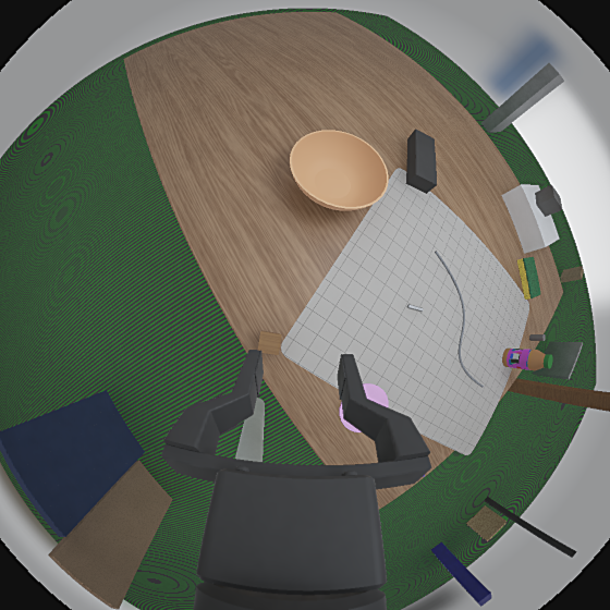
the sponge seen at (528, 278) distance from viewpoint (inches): 17.1
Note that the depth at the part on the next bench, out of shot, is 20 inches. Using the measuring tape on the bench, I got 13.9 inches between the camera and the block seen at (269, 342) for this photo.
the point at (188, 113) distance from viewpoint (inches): 15.5
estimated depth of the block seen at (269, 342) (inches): 13.9
